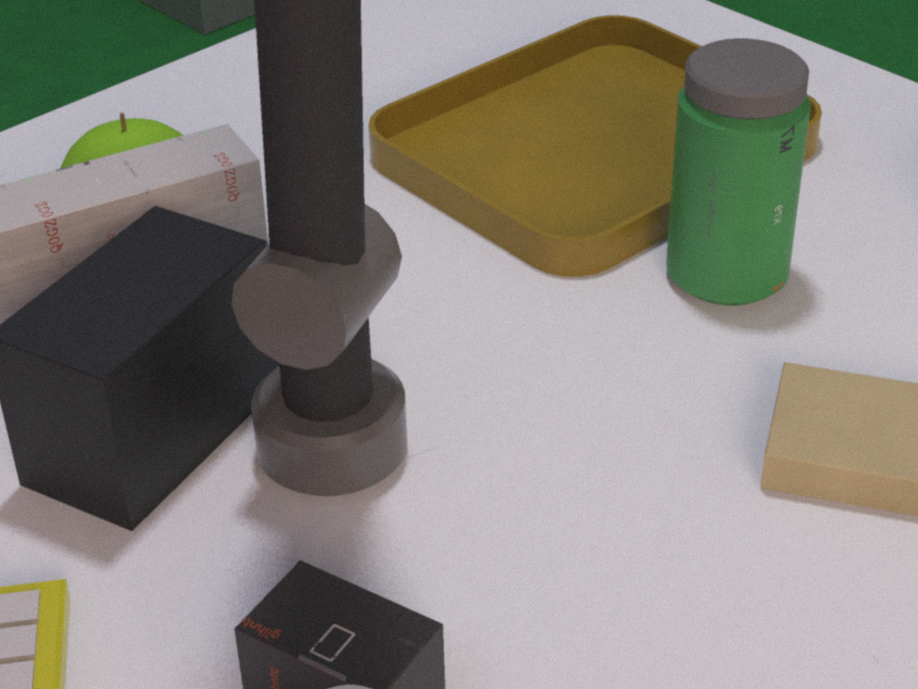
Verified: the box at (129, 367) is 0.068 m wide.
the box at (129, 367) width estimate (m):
0.068
